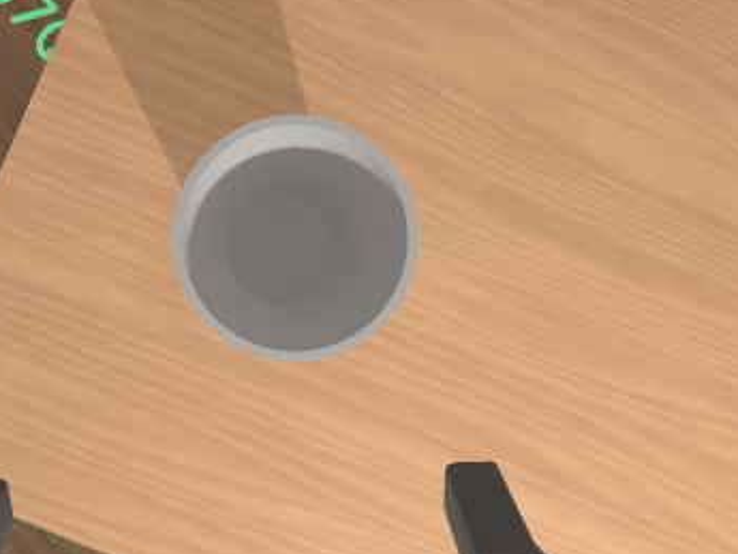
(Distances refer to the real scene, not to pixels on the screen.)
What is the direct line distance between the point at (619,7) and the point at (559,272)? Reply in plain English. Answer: About 0.111 metres, straight-line.
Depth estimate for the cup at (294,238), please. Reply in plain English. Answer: Maybe 0.315 metres.
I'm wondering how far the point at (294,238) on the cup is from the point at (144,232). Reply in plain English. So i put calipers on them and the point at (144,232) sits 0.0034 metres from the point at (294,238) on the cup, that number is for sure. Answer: It looks closer to 0.06 metres, so I'd double-check that 0.0034 metres.
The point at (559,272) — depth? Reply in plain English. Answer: Depth: 0.336 metres.
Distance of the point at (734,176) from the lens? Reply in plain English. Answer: Maybe 0.348 metres.
